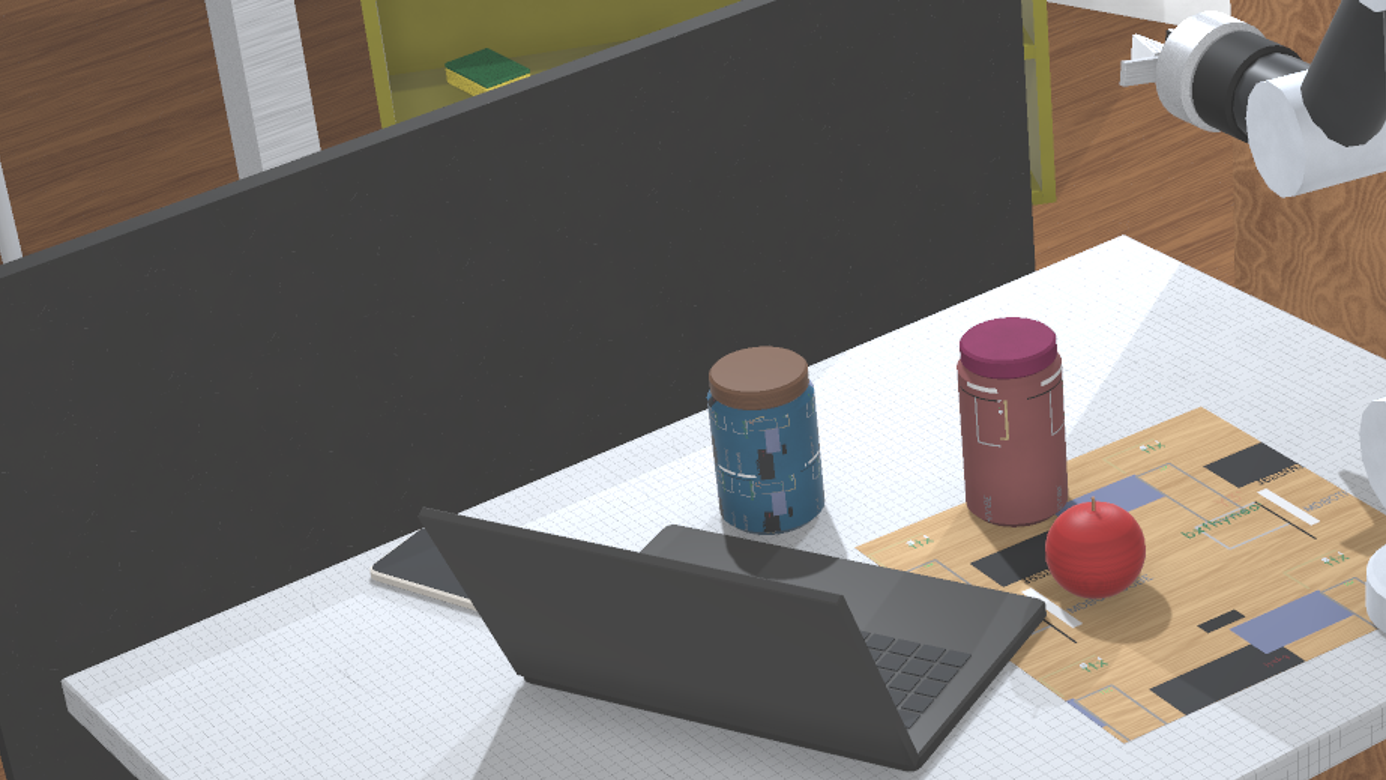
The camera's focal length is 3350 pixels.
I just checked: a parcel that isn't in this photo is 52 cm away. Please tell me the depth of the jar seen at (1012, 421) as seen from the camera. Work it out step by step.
Physical size ≈ 14.7 cm
Edge pixels: (1005, 317), (1020, 526)
Size in the image = √((1020 − 1005)² + (526 − 317)²) = 210 px
Depth = focal length × physical size / size in the image = 3350 × 14.7 / 210 = 234.5 cm
